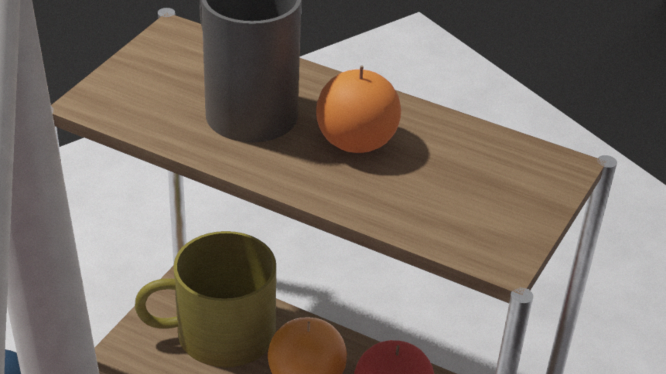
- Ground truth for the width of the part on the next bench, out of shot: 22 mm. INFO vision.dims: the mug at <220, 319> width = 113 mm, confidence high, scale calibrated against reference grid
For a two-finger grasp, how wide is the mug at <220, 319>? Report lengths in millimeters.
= 113
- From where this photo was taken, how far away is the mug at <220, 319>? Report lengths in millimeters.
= 1075
